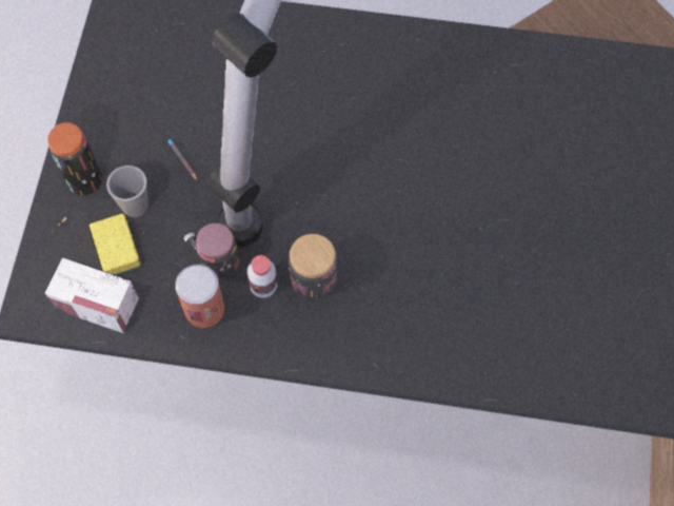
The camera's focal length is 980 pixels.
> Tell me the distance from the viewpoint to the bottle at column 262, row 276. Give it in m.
1.57 m
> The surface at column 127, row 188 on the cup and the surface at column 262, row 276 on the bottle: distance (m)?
0.31 m
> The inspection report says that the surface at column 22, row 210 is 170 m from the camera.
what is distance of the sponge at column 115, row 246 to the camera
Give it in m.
1.64 m
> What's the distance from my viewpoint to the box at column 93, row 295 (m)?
1.55 m
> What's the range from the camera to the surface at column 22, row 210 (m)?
That 170 m doesn't fit this picture. I'd estimate 2.67 m.
